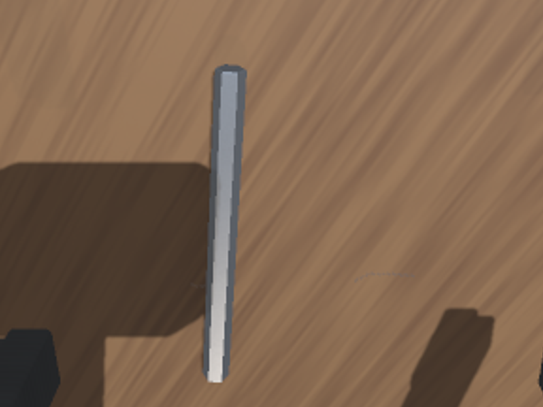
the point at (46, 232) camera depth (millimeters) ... 160
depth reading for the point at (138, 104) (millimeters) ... 144
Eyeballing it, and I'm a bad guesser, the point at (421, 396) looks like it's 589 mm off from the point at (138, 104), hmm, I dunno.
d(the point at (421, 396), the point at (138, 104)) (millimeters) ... 106
